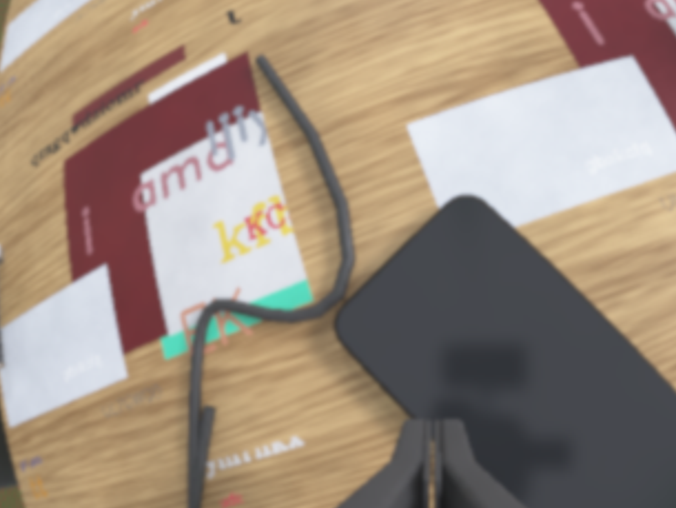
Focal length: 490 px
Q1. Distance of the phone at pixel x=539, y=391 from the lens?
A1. 14 centimetres

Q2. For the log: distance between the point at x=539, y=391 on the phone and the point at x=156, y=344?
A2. 15 centimetres

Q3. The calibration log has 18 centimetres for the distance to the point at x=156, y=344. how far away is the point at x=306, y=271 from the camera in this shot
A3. 17 centimetres

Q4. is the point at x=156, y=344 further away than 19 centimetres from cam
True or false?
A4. false

